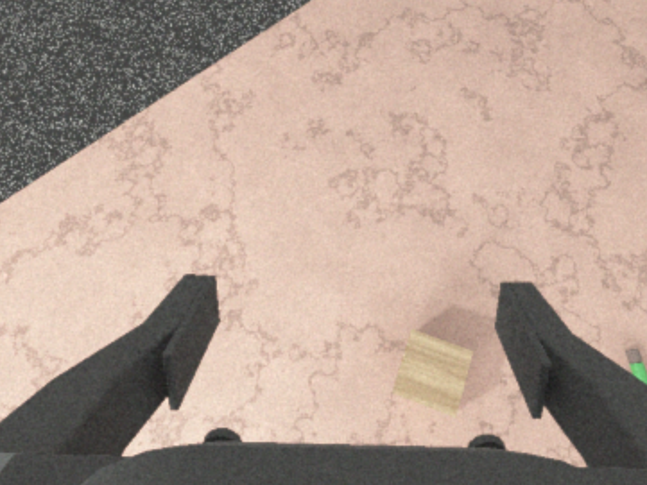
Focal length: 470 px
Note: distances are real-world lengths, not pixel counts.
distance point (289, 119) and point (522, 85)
I'd say 0.22 m.
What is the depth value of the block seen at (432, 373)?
Its depth is about 0.31 m.
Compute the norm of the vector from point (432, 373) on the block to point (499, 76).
The distance is about 0.27 m.
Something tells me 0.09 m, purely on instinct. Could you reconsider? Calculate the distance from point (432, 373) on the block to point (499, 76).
Roughly 0.27 m.
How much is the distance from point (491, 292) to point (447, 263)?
I get 0.04 m.
